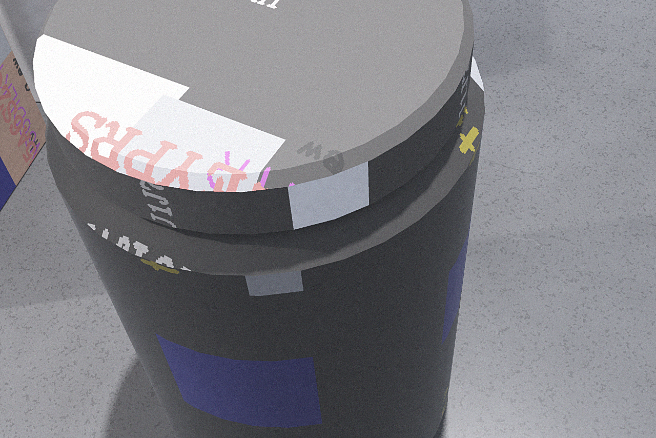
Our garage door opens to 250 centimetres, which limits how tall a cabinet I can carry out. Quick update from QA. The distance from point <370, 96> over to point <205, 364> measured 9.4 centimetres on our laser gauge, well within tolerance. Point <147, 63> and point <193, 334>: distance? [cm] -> 7.2 centimetres
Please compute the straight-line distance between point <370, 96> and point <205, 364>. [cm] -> 9.4 centimetres
